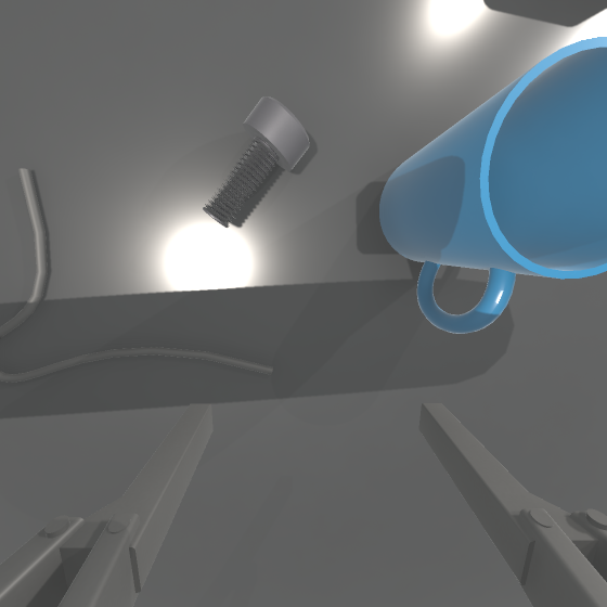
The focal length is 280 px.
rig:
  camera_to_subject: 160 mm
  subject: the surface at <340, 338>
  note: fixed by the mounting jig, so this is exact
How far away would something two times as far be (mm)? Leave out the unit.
320
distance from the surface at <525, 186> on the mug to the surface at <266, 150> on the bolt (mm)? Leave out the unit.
112
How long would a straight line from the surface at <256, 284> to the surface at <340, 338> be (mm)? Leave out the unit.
57
